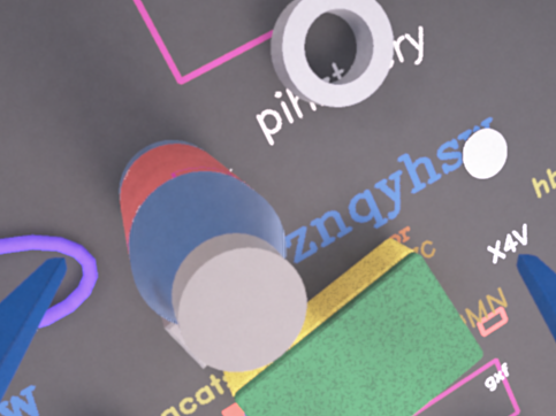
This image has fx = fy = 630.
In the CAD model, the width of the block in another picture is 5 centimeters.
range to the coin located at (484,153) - 32 centimeters
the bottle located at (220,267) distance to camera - 14 centimeters
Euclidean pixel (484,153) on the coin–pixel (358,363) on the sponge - 12 centimeters
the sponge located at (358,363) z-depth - 29 centimeters
